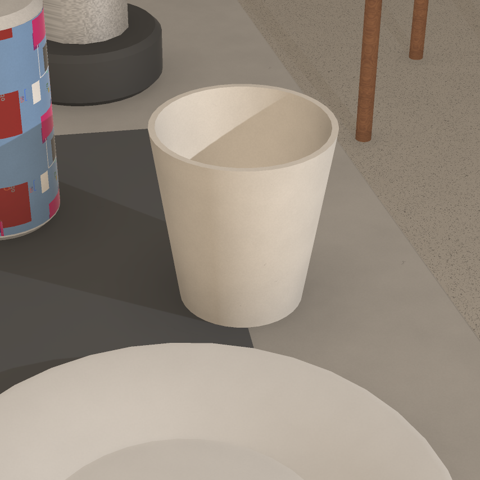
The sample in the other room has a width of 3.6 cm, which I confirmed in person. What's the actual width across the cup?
7.3 cm.
